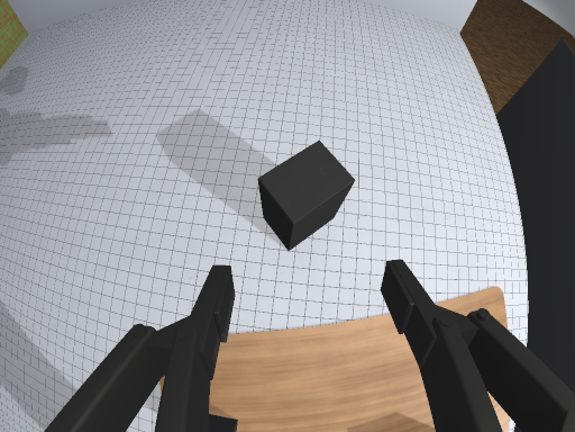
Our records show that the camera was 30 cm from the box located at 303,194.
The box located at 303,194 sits 30 cm from the camera.
